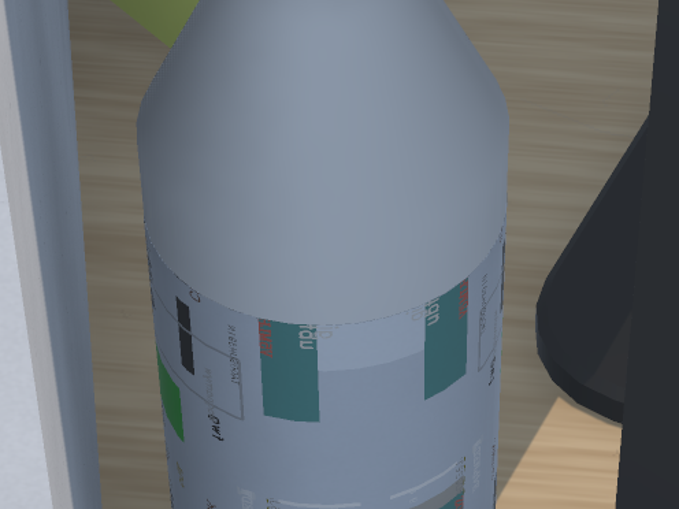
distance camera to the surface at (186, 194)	376 mm
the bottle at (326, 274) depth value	373 mm
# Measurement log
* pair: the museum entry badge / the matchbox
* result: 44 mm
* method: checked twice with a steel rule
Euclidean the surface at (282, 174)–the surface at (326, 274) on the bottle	17 mm
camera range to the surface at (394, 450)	403 mm
